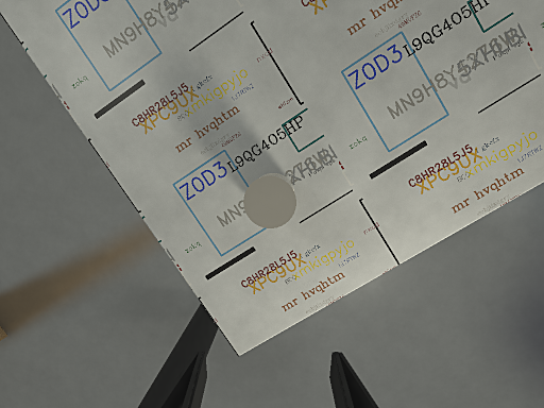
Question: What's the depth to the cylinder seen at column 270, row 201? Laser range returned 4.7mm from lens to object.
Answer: About 315mm, going by the photo. Is 4.7mm a typo?

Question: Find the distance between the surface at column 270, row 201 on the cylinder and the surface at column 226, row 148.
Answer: about 113mm

